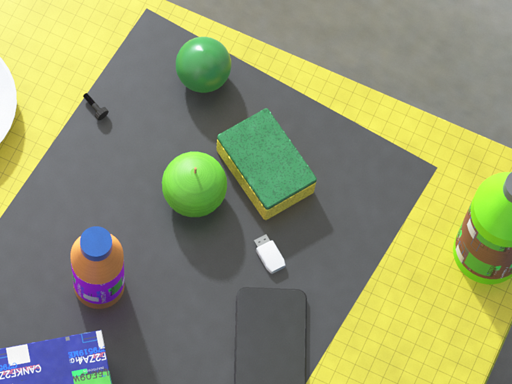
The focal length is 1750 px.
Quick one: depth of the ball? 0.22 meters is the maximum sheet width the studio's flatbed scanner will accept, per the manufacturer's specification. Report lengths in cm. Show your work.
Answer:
Actual span ~ 5.6 cm
Endpoints: (175, 64), (231, 64)
Span in pixels = 231 - 175 = 56 px
Depth = focal length * actual span / span in pixels = 1750 * 5.6 / 56 = 175.0 cm
